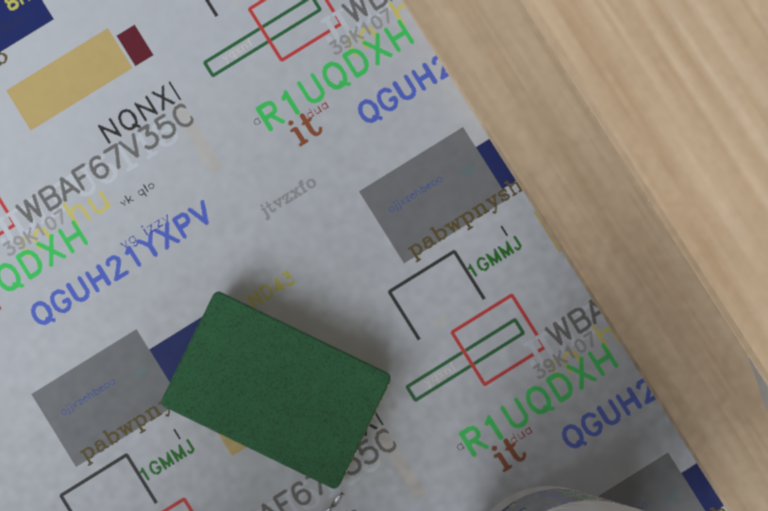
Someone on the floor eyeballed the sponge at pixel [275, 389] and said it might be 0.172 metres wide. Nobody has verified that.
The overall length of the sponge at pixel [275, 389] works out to 0.087 metres.
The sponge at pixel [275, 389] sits 0.707 metres from the camera.
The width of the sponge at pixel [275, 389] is 0.056 metres.
